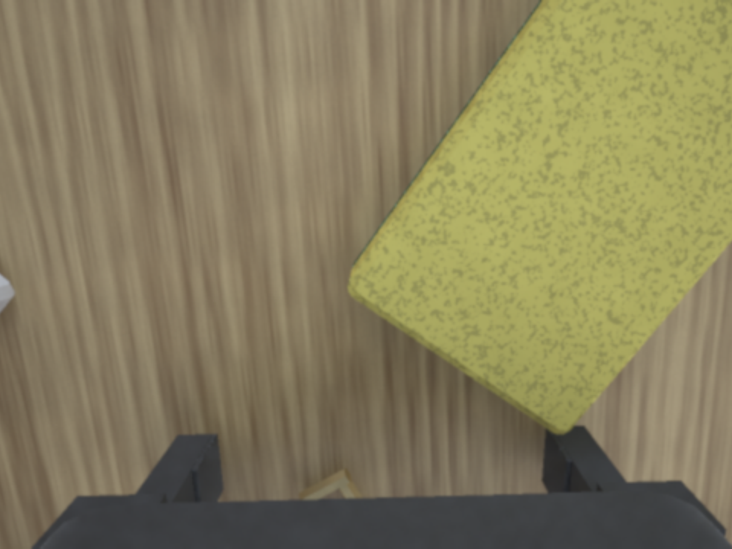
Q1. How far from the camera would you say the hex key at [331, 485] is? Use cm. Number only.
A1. 14.3

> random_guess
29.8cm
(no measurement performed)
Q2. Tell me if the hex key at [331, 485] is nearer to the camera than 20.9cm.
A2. Yes.

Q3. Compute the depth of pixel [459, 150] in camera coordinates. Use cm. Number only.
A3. 10.3

